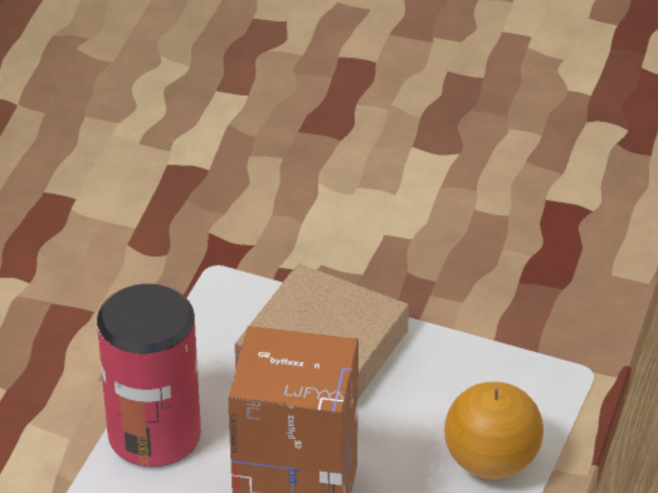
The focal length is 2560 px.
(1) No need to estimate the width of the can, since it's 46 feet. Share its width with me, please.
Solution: Roughly 0.2 feet. The 46 feet figure must have the wrong number or unit.
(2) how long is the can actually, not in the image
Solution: 0.4 feet
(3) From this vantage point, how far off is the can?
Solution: 5.6 feet
